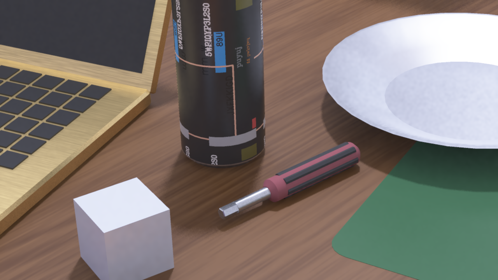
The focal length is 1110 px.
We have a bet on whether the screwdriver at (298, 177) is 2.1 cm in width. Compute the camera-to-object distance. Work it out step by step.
True size ≈ 1.5 cm
Edge pixels: (283, 170), (294, 194)
Size in the image = sqrt((294 - 283)^2 + (194 - 170)^2) = 26 px
Distance from the camera = focal length * true size / size in the image = 1110 * 1.5 / 26 = 64.0 cm
